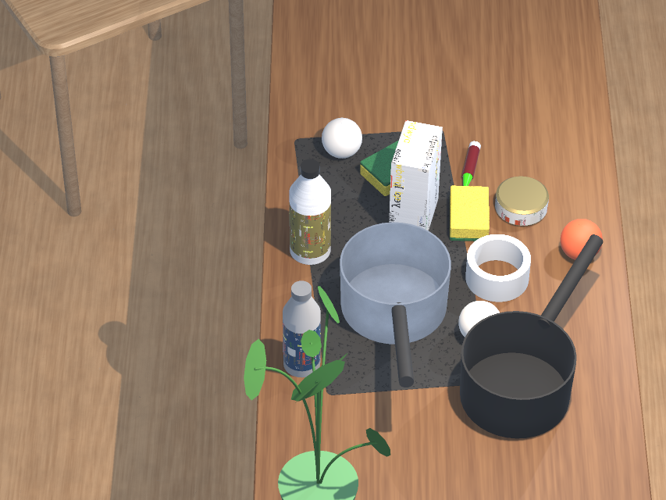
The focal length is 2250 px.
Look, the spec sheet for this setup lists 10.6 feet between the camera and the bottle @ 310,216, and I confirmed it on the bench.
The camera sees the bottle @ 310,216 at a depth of 10.6 feet.
